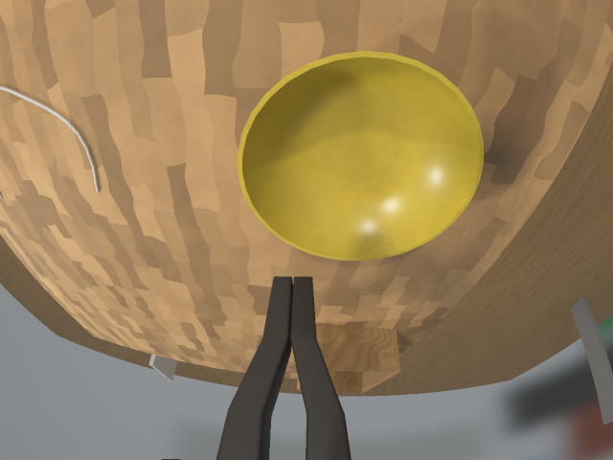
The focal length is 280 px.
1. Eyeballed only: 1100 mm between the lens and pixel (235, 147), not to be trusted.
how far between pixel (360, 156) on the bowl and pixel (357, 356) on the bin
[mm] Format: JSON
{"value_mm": 298}
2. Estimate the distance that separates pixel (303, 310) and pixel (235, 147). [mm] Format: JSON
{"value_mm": 142}
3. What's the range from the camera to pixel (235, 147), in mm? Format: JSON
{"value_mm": 204}
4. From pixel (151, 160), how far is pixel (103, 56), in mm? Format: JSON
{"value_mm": 99}
